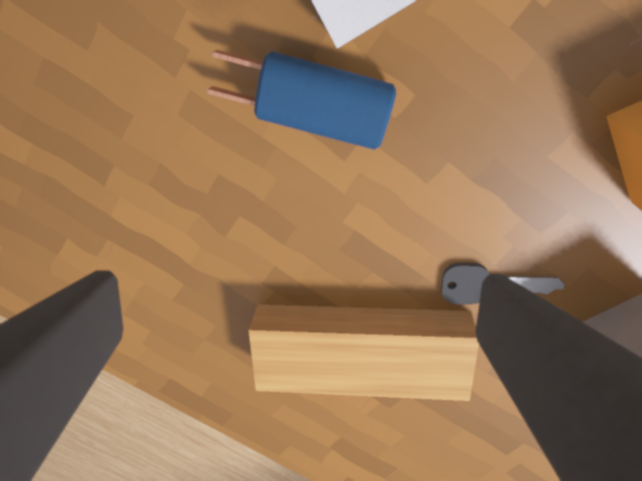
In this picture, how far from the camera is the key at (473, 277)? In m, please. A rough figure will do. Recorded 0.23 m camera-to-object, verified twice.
0.23 m
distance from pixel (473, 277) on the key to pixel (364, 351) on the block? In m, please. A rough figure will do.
around 0.06 m
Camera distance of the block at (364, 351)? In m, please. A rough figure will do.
around 0.23 m
